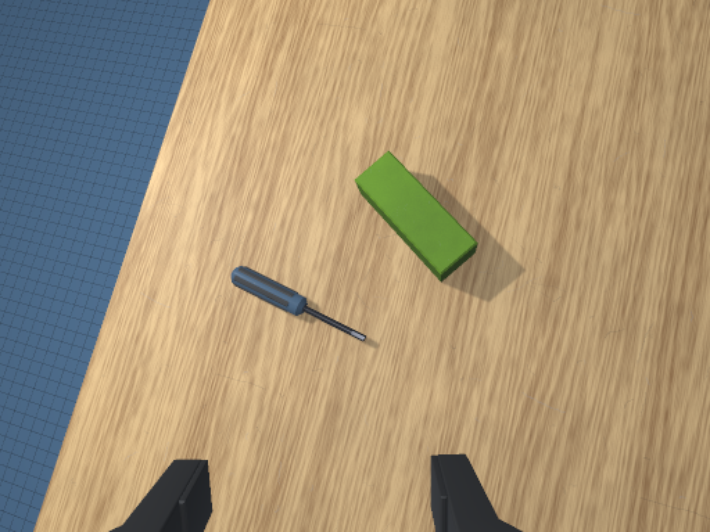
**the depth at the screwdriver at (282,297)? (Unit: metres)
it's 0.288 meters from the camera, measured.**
0.288 meters

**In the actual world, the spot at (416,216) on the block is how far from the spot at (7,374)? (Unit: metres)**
roughly 1.019 meters

